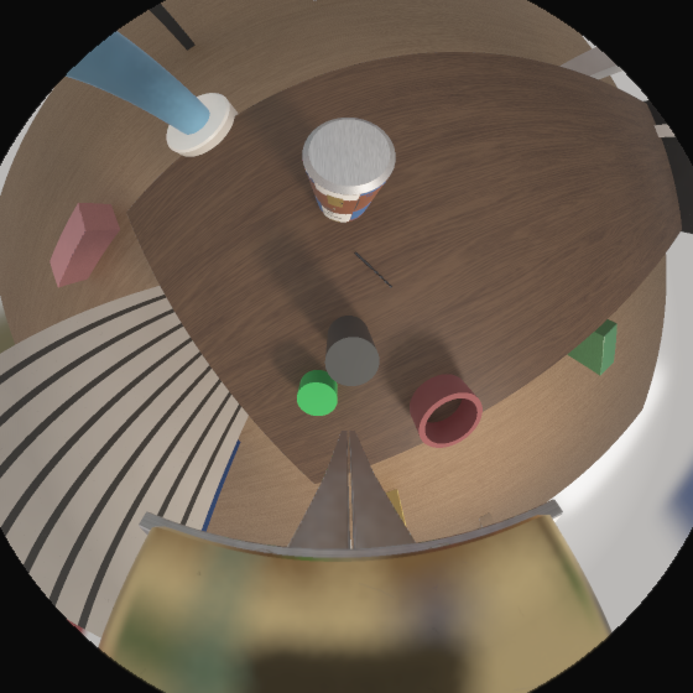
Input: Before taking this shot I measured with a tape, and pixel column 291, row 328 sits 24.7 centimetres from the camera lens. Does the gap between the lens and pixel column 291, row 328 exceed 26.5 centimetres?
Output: No.
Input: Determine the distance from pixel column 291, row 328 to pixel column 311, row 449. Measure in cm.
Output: 17.4 centimetres.
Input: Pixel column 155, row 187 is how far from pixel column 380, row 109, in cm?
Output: 26.1 centimetres.
